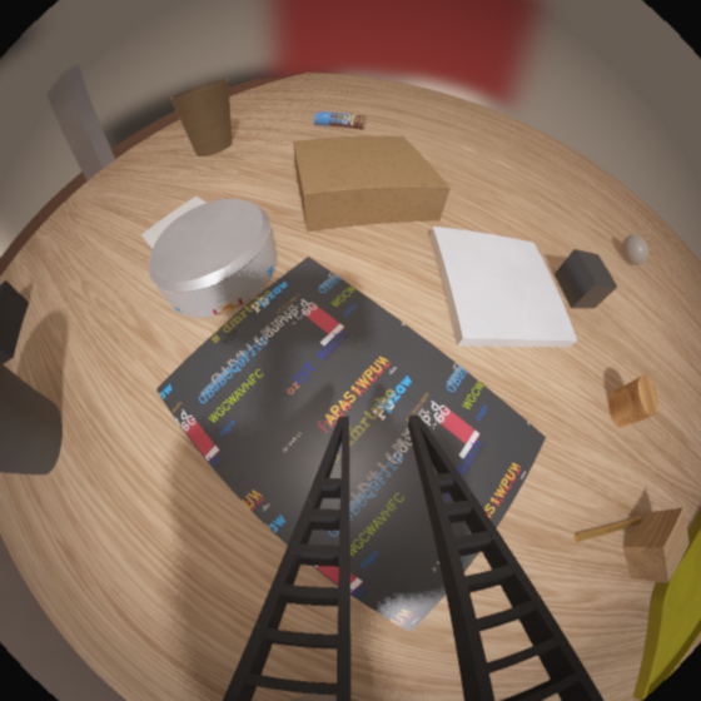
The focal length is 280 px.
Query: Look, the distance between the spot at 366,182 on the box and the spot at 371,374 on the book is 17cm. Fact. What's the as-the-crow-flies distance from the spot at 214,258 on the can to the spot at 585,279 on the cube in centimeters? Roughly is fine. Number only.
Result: 32
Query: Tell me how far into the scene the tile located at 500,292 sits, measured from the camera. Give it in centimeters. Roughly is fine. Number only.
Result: 21
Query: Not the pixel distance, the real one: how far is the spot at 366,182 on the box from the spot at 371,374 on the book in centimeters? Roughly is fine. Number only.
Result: 17
